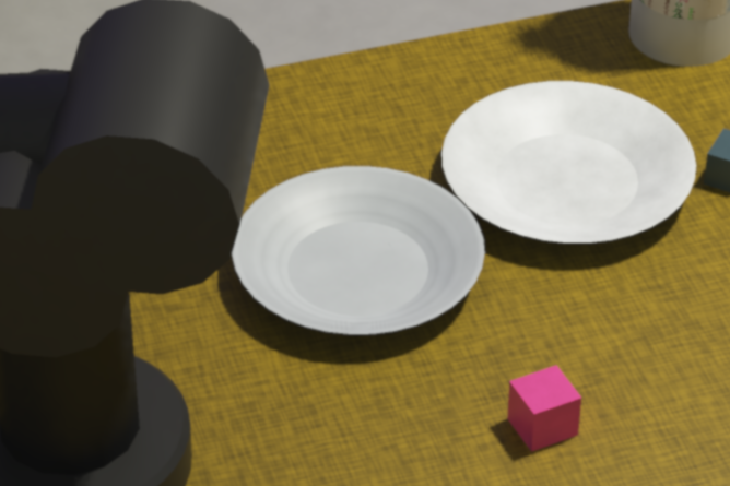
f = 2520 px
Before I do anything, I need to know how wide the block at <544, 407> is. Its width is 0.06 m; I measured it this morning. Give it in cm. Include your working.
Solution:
Physical size ~ 6.0 cm (your figure)
So the width is 6.0 cm.
